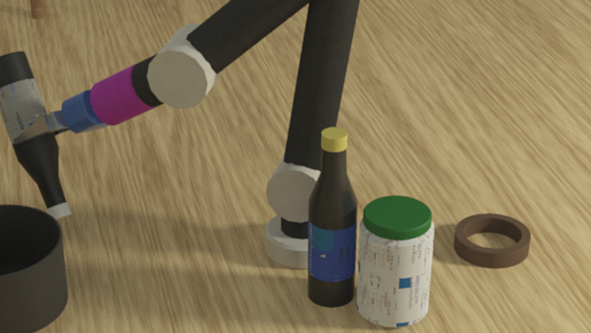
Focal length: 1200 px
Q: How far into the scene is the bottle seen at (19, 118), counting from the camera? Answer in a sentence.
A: The camera depth at the bottle seen at (19, 118) is 1.62 m.
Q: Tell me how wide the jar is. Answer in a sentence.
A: The jar measures 0.09 m across.
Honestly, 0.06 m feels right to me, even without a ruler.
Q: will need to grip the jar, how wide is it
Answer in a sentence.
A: In reality, the jar is 0.09 m wide.
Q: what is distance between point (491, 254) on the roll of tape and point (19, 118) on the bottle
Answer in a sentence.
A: The straight-line distance between point (491, 254) on the roll of tape and point (19, 118) on the bottle is 0.66 m.
